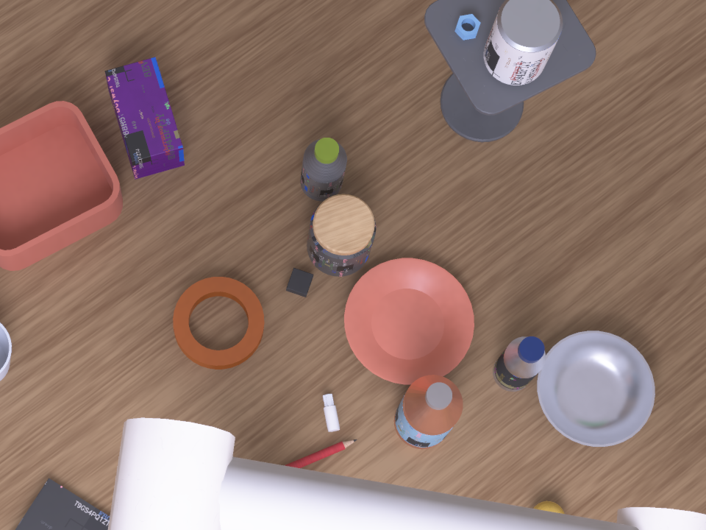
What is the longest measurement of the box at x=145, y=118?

Roughly 0.14 m at its longest.

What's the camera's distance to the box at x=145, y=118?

Somewhere near 2.1 m.

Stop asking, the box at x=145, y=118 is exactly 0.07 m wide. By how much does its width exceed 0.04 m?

That comes to 0.03 m.

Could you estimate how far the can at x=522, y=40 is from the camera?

The depth is 1.89 m.

